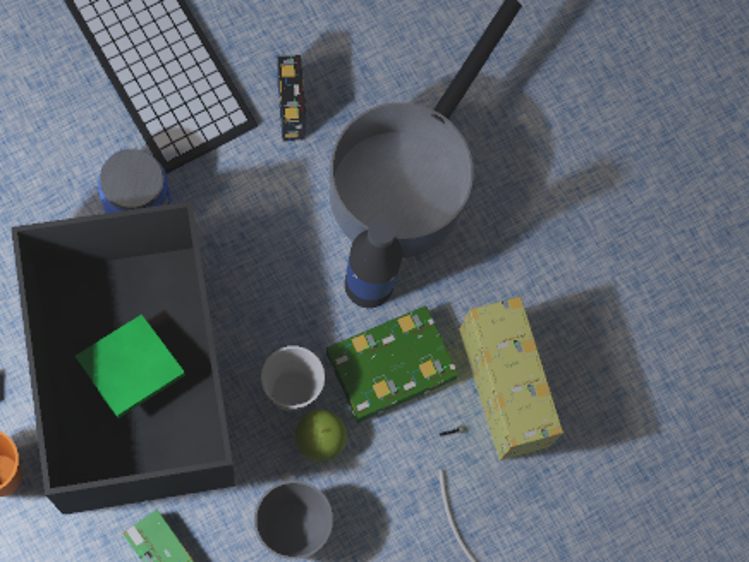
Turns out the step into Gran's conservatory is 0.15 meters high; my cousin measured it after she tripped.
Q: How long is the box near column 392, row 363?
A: 0.13 meters
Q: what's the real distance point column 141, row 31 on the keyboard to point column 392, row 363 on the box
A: 0.52 meters
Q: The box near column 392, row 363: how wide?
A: 0.09 meters
